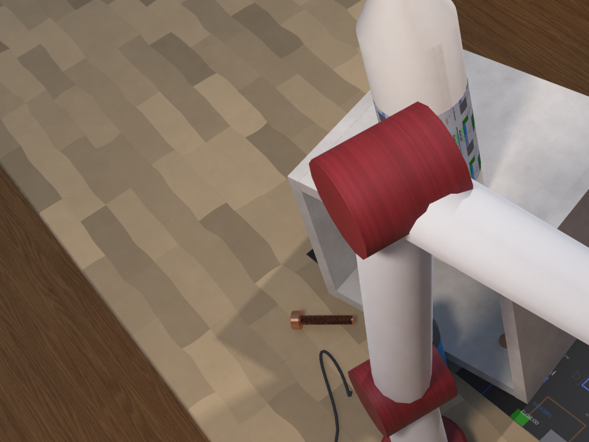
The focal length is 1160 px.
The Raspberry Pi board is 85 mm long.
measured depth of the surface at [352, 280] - 1381 mm.
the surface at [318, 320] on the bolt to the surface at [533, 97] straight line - 359 mm.
